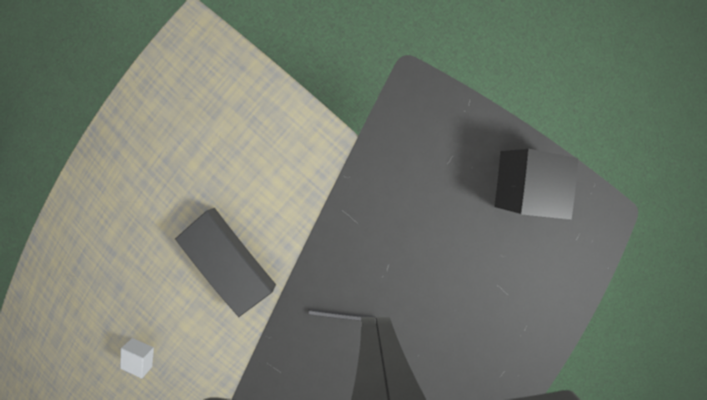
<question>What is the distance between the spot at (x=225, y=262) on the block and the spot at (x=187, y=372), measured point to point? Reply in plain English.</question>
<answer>In the real scene, the spot at (x=225, y=262) on the block and the spot at (x=187, y=372) are separated by 0.173 meters, point to point.</answer>
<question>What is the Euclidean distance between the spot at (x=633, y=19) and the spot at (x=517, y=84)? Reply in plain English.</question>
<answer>A straight line from the spot at (x=633, y=19) to the spot at (x=517, y=84) would be 0.801 meters long.</answer>
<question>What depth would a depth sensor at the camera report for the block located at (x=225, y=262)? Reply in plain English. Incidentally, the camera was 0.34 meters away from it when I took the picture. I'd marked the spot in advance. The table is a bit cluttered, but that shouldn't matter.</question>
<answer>The block located at (x=225, y=262) is at a depth of 0.34 meters.</answer>
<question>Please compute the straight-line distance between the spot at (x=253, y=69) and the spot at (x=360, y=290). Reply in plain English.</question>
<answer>The distance from the spot at (x=253, y=69) to the spot at (x=360, y=290) is 0.258 meters.</answer>
